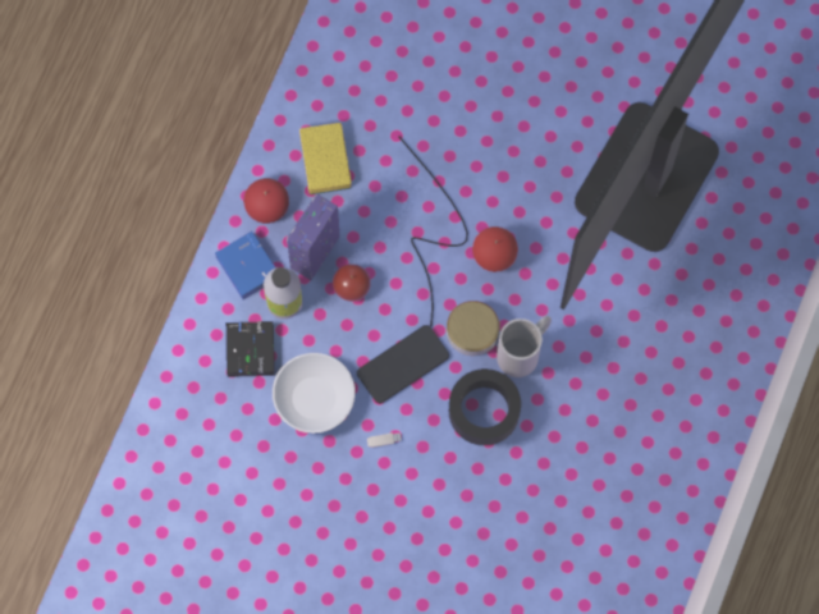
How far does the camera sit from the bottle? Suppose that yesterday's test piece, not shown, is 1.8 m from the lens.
4.19 m

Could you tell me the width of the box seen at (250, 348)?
0.07 m

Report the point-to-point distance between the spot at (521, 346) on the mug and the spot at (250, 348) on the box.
0.43 m

